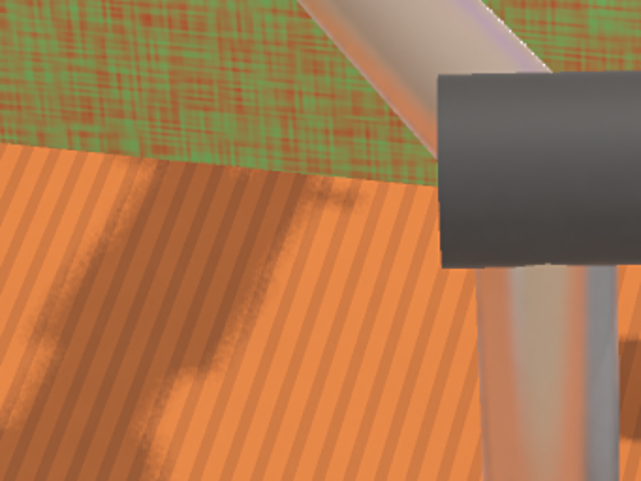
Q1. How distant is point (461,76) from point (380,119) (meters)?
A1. 1

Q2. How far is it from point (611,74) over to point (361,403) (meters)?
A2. 0.5

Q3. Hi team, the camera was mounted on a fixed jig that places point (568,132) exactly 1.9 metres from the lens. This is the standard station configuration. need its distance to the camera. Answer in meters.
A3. 1.9

